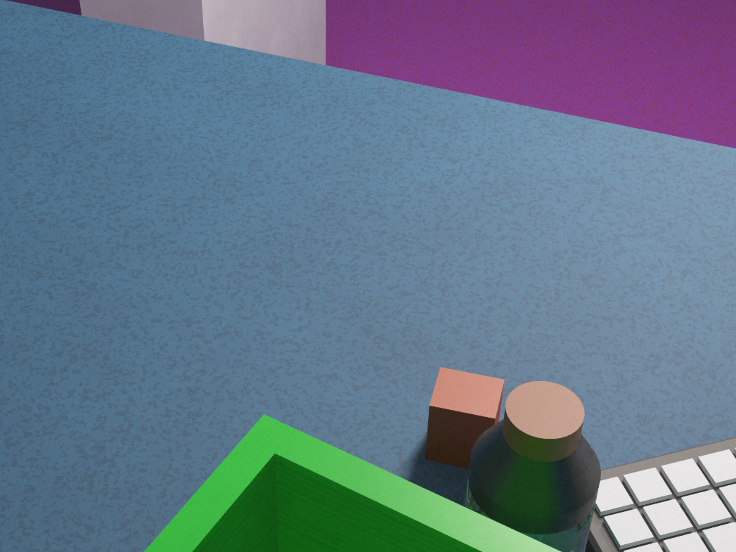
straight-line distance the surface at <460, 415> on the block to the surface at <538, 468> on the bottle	0.098 m
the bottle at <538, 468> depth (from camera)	0.486 m
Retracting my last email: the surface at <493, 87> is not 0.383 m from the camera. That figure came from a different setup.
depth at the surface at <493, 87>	2.097 m
